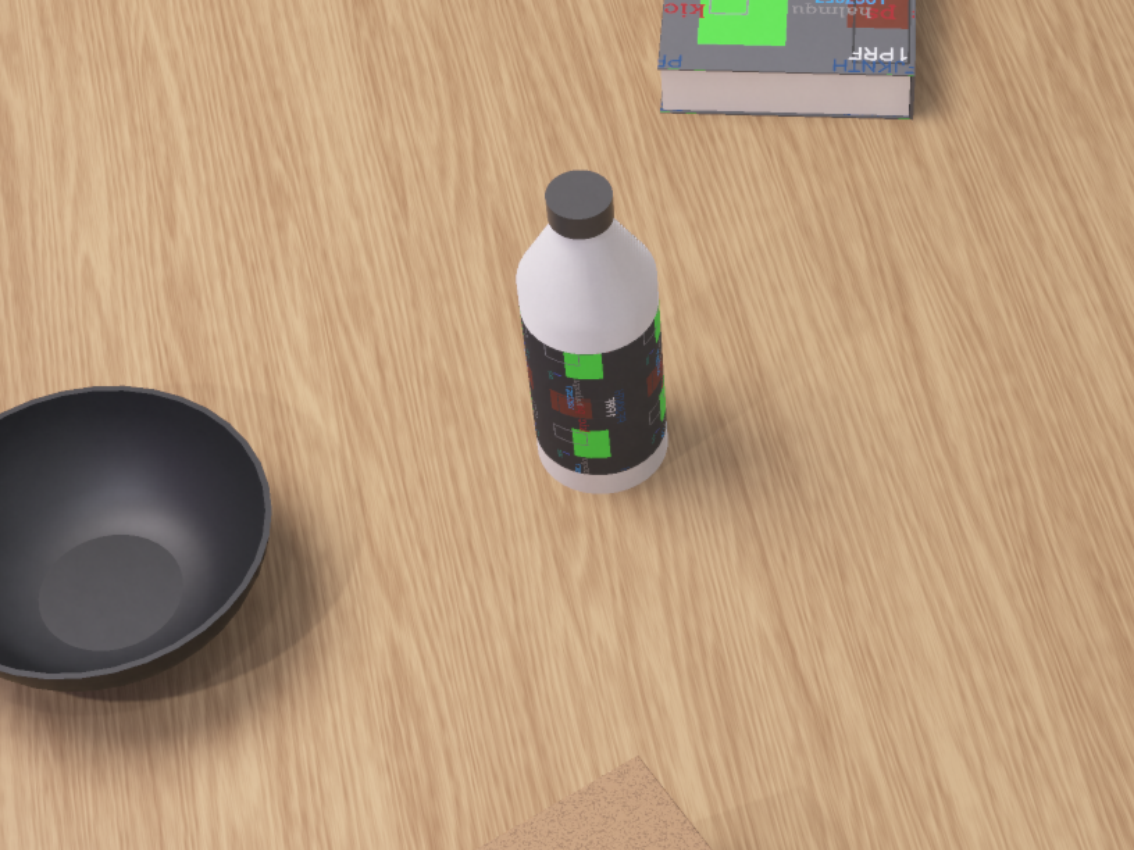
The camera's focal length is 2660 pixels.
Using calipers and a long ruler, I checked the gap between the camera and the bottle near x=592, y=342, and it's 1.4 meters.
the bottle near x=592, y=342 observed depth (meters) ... 1.4
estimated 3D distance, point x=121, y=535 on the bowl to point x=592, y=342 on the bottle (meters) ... 0.3
